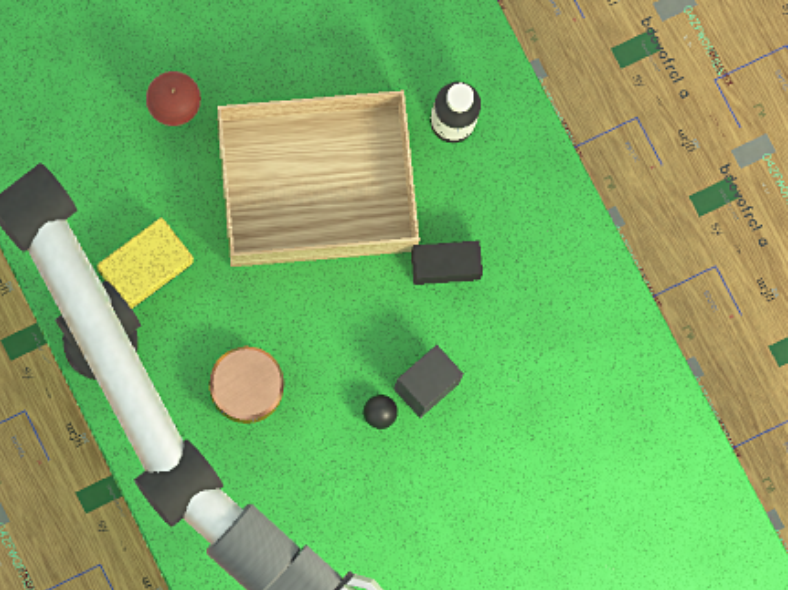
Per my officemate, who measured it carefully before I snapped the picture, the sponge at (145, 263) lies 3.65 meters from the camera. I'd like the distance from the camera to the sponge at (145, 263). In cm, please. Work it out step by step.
Distance from the camera ≈ 365.0 cm (as stated)
No estimate is needed, so the answer is 365.0 cm.
